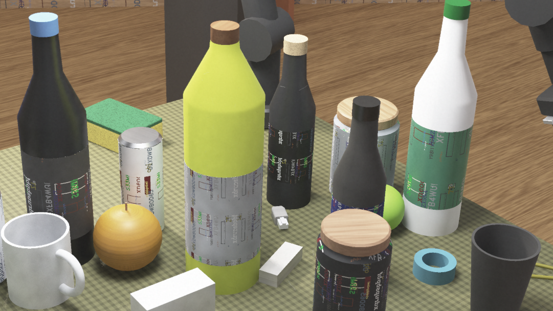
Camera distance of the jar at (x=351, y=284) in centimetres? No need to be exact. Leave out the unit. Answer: 93
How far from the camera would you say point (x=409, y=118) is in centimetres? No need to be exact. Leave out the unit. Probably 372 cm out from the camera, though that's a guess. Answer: 343
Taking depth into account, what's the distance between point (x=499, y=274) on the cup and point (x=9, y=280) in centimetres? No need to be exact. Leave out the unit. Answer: 54
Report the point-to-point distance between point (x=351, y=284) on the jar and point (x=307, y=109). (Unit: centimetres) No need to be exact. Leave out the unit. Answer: 32
